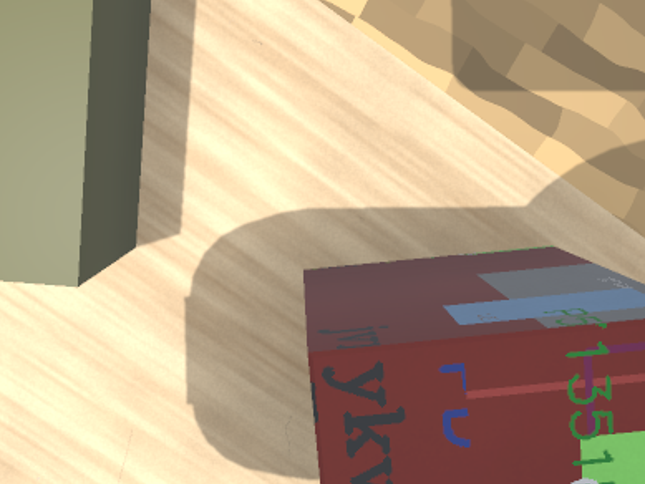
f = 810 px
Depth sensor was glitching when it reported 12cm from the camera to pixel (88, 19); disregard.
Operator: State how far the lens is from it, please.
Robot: About 15.8cm.
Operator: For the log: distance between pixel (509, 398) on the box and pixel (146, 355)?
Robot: Looks like 12.1cm.
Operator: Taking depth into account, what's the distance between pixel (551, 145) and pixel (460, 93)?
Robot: They're about 2.9cm apart.
